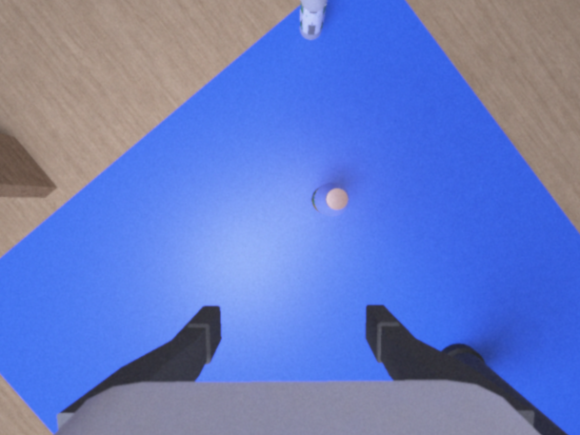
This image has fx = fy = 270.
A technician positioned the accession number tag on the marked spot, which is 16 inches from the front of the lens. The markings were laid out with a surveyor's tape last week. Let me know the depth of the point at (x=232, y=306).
About 21.3 inches

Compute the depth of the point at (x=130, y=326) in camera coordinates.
About 21.5 inches

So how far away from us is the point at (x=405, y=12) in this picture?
About 19.7 inches

